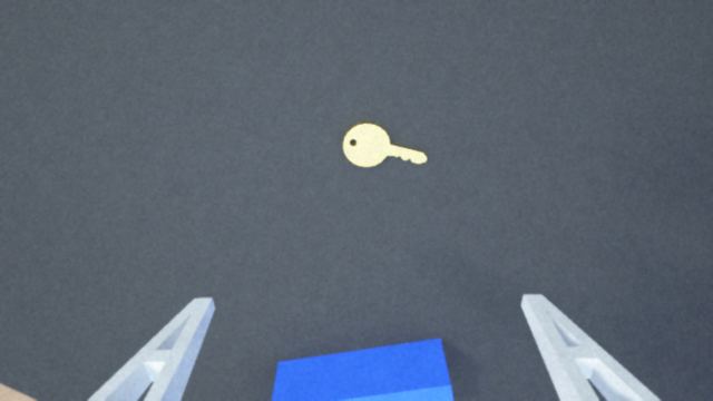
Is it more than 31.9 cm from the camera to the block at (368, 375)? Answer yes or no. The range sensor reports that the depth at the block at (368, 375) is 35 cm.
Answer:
yes
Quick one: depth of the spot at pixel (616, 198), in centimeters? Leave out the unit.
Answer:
29.5
